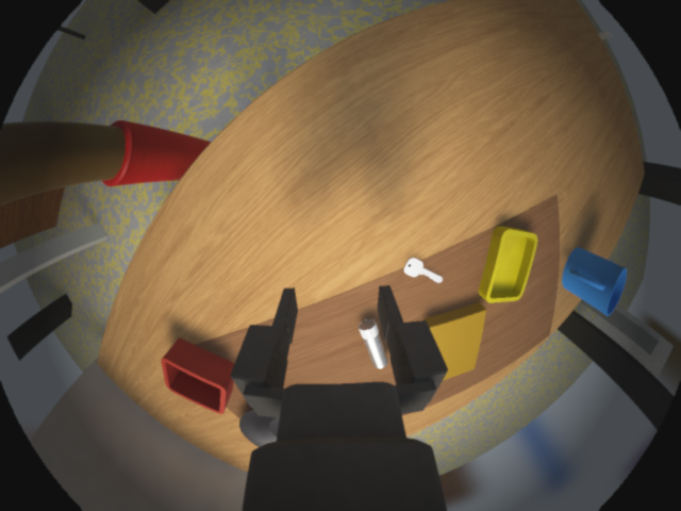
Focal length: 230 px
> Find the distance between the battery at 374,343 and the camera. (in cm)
Its depth is about 25cm.
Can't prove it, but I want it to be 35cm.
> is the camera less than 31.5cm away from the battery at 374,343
Yes.
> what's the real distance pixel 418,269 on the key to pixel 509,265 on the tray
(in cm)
My estimate is 14.3cm.
